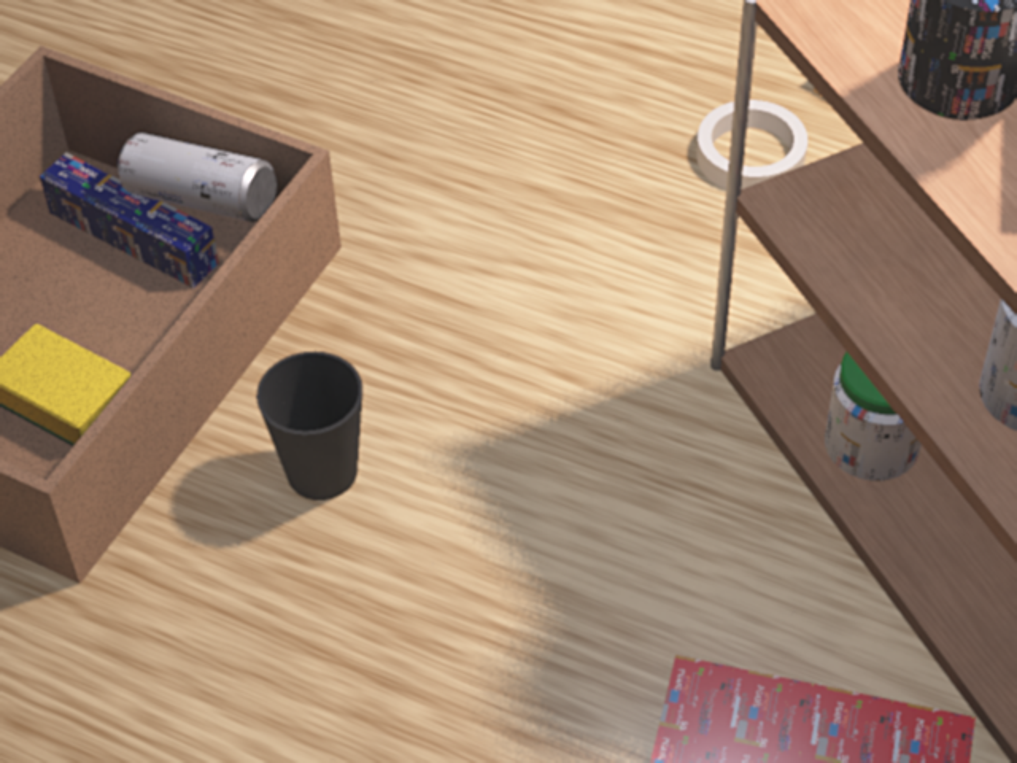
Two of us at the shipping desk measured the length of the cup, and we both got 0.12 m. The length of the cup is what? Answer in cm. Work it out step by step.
True size ≈ 12.0 cm (your figure)
There's nothing to calculate: the length is 12.0 cm.
